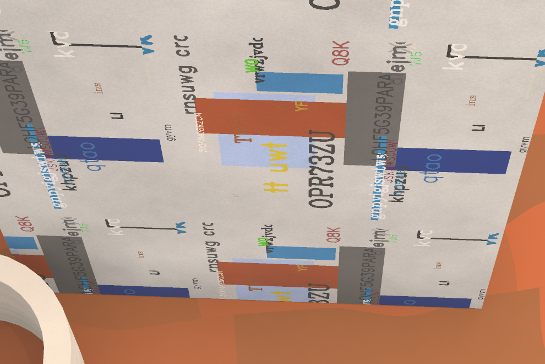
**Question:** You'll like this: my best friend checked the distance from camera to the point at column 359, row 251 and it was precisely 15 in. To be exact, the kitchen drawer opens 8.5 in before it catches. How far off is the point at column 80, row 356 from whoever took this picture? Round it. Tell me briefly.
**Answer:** 15 in from the camera.

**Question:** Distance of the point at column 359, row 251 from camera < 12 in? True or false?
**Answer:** False

